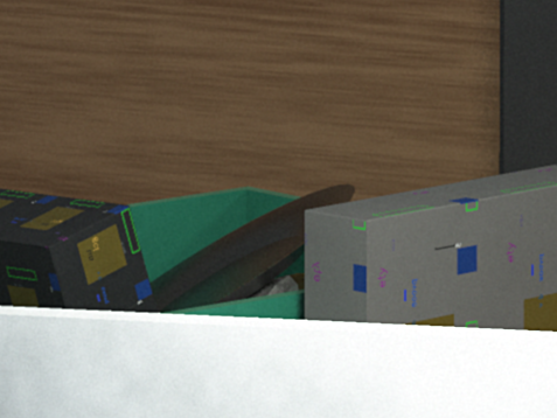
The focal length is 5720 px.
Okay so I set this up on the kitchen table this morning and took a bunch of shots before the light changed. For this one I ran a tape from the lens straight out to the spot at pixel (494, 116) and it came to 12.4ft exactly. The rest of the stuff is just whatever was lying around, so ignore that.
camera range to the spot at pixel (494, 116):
12.4ft
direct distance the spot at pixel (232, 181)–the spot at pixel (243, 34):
0.3ft
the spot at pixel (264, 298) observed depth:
10.9ft
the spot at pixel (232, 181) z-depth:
12.7ft
